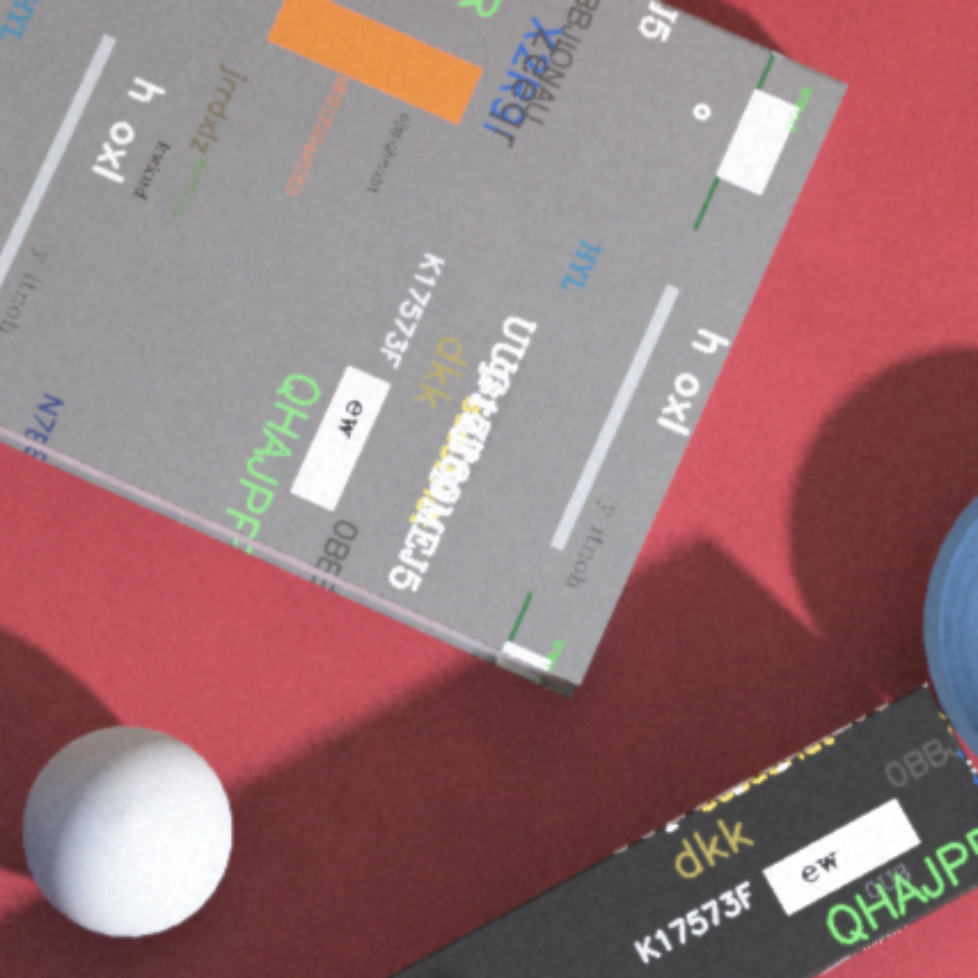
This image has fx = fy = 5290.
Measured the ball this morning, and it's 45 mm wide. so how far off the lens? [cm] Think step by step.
Physical size ≈ 4.5 cm (given)
Endpoints: (24, 831), (230, 831)
Apparent size = 230 - 24 = 206 px
Depth = focal length * physical size / apparent size = 5290 * 4.5 / 206 = 115.6 cm
